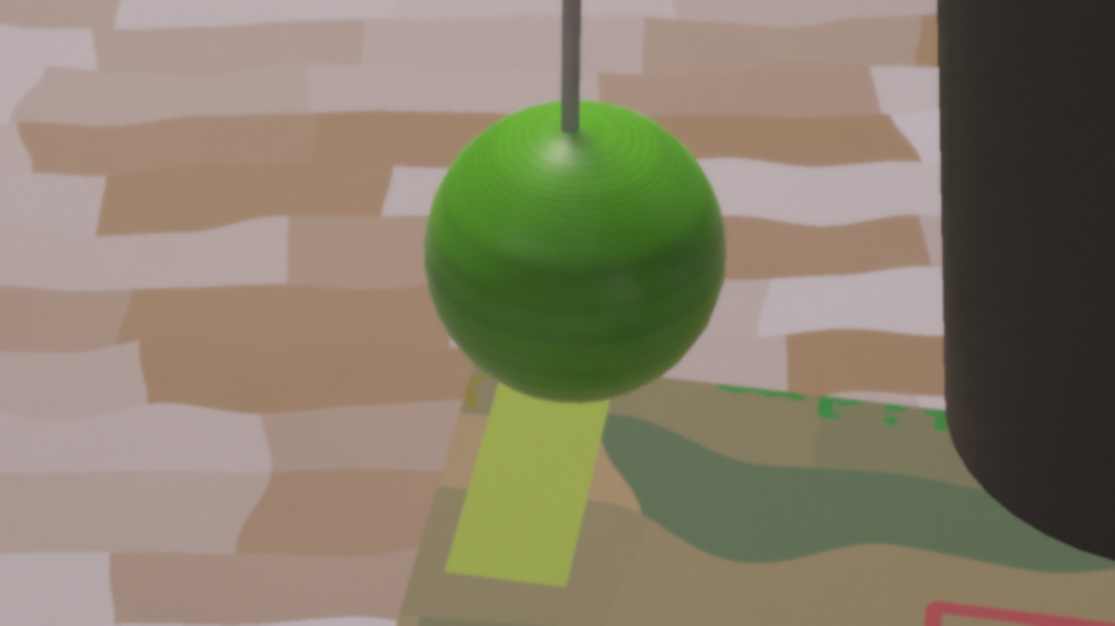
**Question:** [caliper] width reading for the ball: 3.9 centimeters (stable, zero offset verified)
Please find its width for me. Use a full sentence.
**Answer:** In reality, the ball is 3.9 centimeters wide.

